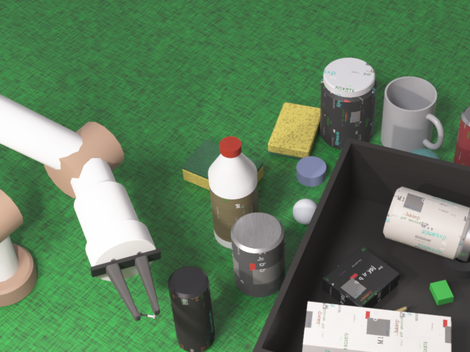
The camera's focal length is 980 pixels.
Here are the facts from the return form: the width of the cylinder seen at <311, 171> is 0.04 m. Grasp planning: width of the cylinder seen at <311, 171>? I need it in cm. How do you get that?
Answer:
Physical size = 4.0 cm (your figure)
There's nothing to calculate: the width is 4.0 cm.
